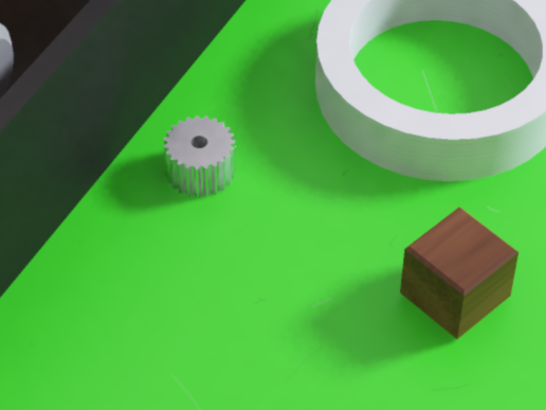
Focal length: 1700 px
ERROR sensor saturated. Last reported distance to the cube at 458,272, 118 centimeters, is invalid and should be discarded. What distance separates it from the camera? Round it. Roughly 59 centimeters.
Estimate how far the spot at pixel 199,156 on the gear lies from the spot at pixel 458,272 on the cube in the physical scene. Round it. Roughly 11 centimeters.
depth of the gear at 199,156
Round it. Roughly 64 centimeters.
